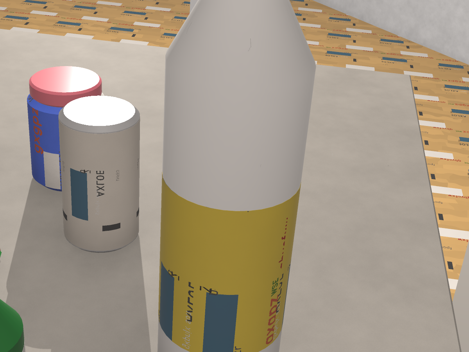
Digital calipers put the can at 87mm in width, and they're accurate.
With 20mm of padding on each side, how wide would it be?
That would be 127mm.
